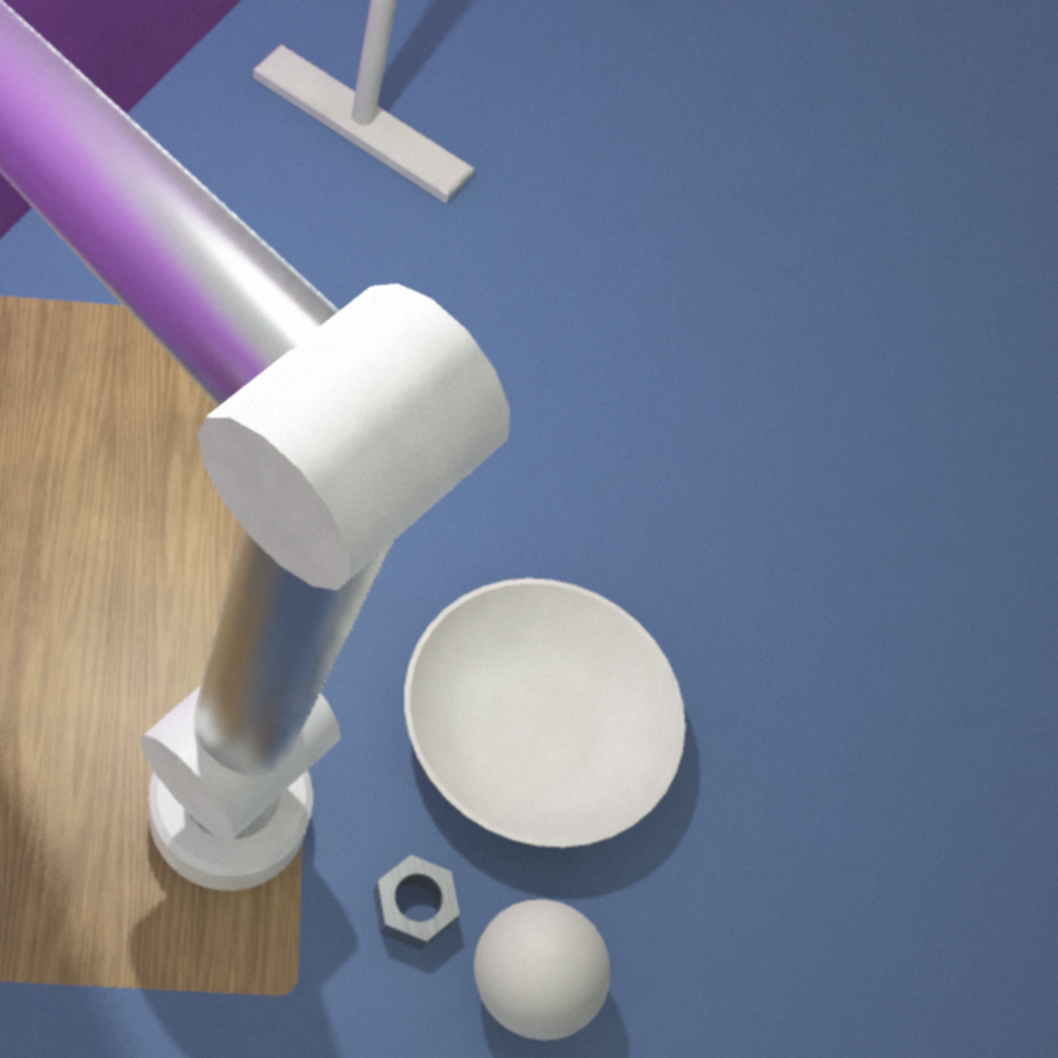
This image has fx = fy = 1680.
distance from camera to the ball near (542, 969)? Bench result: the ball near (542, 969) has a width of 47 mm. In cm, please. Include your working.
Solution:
True size = 4.7 cm (from the question)
Edge pixels: (474, 969), (609, 969)
Size in pixels = 609 - 474 = 135 px
Distance from the camera = focal length * true size / size in pixels = 1680 * 4.7 / 135 = 58.5 cm
